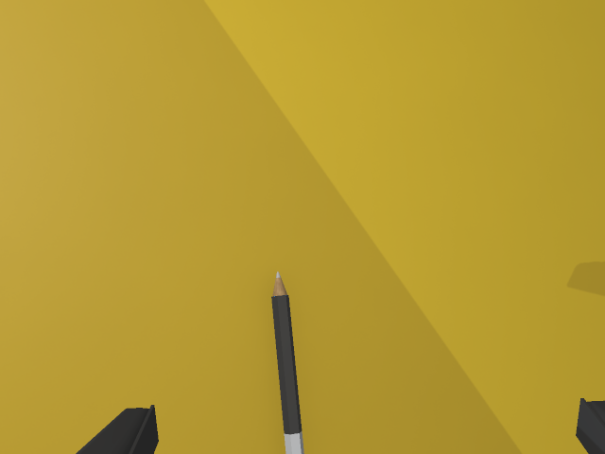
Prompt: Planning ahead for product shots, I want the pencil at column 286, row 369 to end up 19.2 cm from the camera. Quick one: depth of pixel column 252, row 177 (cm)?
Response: 24.3

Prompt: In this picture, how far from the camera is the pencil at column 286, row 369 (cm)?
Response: 22.6

